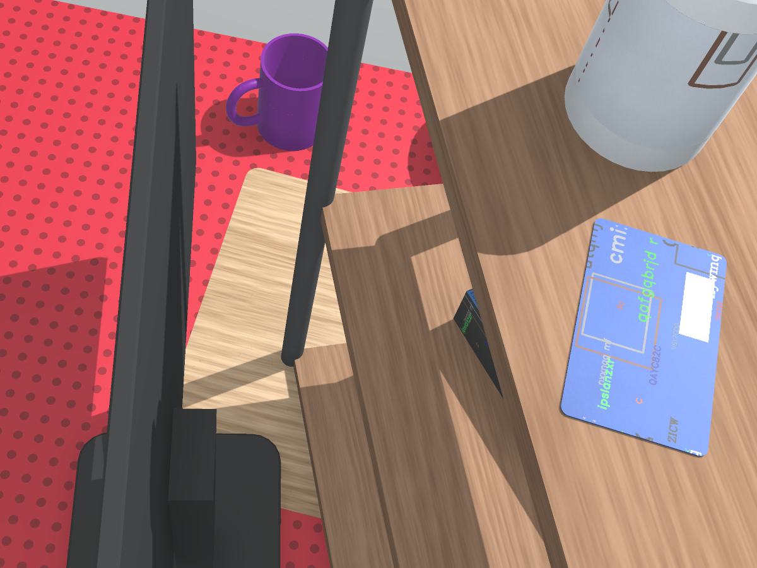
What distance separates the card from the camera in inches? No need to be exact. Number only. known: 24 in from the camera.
24

